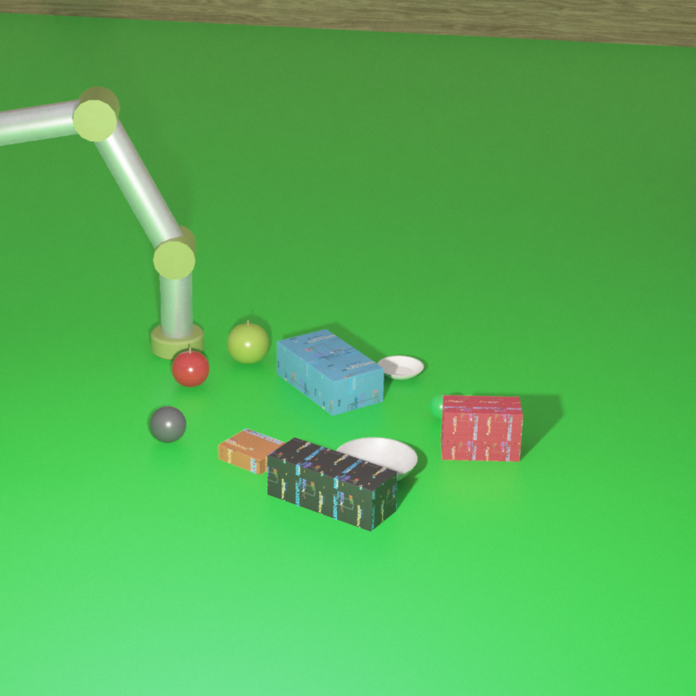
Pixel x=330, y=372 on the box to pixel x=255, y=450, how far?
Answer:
about 0.23 m
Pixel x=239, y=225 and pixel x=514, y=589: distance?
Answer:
about 1.4 m
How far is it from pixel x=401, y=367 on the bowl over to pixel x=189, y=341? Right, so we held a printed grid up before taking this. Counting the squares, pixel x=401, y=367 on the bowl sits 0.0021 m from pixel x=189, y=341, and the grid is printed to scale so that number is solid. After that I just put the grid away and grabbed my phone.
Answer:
That 0.0021 m doesn't fit this picture. I'd estimate 0.36 m.
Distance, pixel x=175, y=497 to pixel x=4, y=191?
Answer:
about 1.36 m
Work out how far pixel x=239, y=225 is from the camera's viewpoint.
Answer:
about 3.37 m
